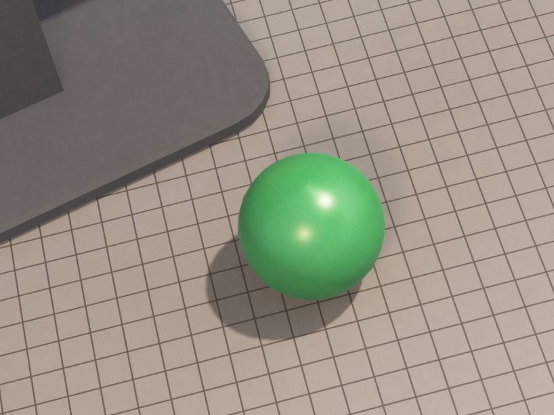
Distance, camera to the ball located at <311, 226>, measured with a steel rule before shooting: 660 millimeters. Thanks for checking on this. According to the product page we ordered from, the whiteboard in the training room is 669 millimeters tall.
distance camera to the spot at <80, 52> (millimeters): 794
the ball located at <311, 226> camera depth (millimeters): 660
